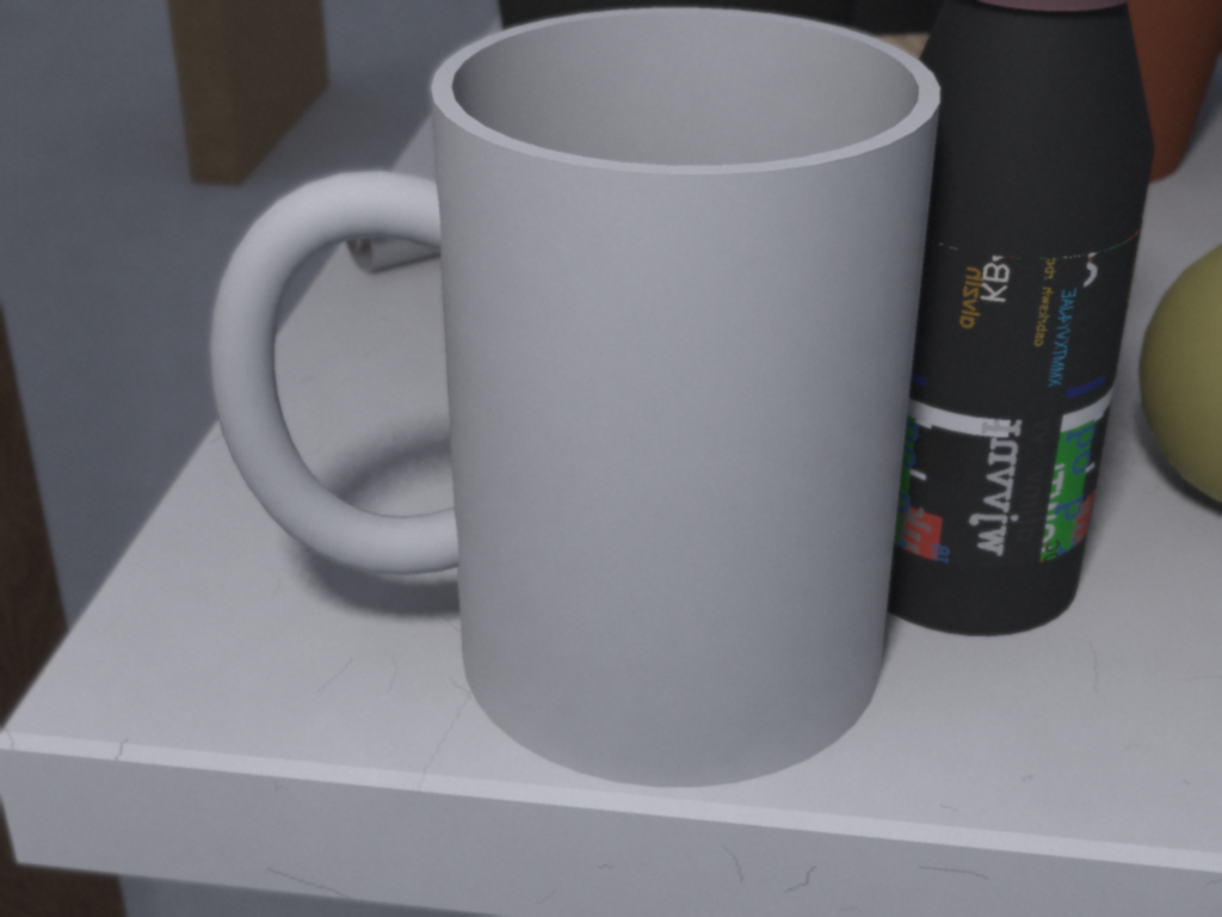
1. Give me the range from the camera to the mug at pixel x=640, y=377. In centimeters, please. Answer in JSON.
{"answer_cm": 23}
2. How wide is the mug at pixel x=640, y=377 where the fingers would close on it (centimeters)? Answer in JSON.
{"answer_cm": 10.7}
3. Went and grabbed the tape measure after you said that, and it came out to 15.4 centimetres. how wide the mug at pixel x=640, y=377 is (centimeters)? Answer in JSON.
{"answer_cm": 15.4}
